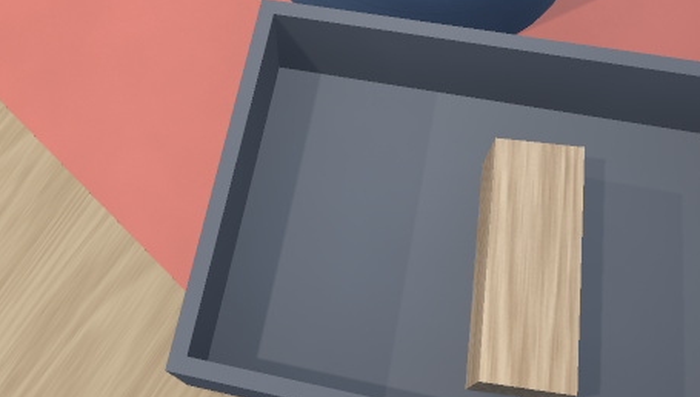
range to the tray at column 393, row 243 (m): 0.24
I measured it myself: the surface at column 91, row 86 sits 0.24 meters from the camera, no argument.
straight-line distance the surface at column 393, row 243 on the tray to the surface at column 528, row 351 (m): 0.05
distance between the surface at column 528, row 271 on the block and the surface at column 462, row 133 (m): 0.05
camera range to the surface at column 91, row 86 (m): 0.24
